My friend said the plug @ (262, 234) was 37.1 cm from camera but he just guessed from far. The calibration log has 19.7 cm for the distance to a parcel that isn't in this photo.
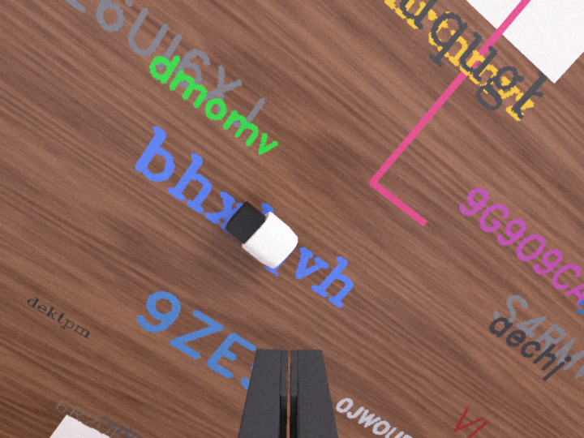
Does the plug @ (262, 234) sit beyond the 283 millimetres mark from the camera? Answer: no
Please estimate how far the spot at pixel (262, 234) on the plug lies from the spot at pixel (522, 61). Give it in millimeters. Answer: My estimate is 130 millimetres.
